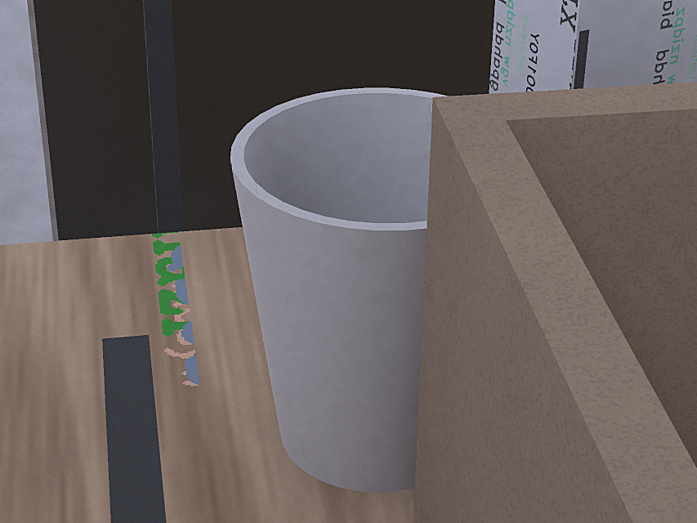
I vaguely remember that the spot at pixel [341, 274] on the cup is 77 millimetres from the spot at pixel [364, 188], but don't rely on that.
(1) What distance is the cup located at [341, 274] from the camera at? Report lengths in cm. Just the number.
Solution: 32.2
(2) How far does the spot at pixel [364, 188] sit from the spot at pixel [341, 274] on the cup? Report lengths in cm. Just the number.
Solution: 6.2
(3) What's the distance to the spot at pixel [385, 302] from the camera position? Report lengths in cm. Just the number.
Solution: 32.6
